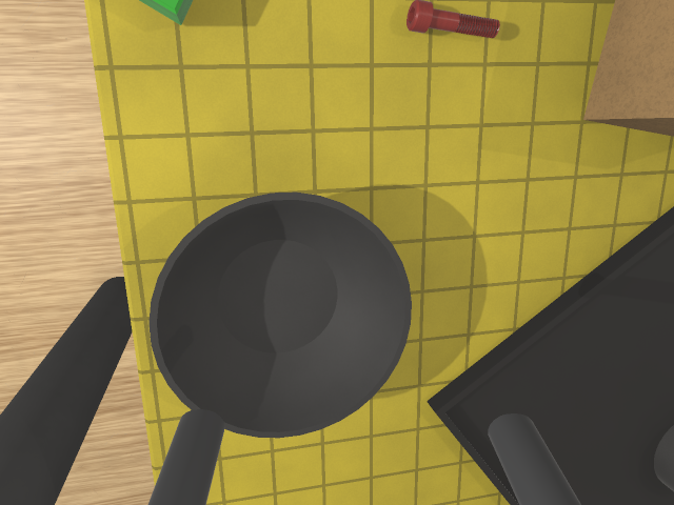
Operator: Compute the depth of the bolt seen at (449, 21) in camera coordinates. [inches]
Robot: 8.1
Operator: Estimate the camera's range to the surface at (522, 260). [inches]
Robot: 10.1
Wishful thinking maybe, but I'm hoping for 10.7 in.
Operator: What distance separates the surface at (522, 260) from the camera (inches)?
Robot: 10.1
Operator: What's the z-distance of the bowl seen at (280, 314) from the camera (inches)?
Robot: 9
